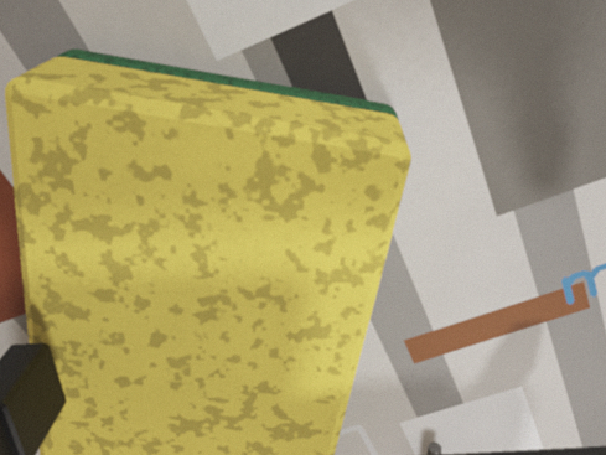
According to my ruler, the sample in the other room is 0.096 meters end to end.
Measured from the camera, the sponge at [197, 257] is 0.105 meters away.
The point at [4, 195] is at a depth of 0.129 meters.
